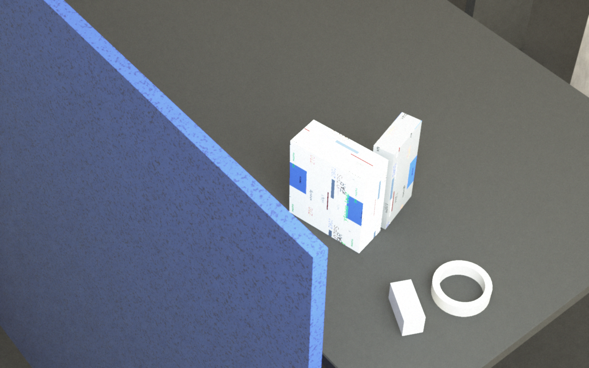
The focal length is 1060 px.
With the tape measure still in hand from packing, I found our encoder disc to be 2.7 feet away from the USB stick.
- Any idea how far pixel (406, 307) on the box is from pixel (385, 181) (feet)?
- approximately 0.7 feet
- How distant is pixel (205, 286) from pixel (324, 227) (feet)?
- approximately 1.6 feet
